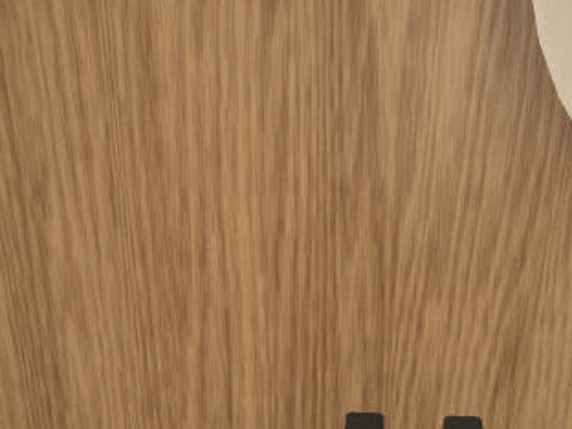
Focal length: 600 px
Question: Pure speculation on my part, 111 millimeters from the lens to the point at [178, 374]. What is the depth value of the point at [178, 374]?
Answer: 191 millimeters

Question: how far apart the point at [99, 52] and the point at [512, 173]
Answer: 113 millimeters

